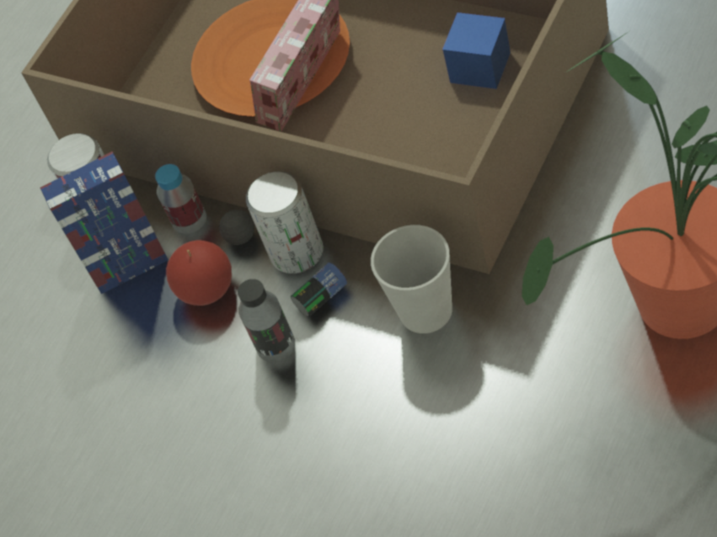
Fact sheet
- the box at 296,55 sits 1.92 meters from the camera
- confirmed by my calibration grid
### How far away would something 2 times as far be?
3.84 meters.

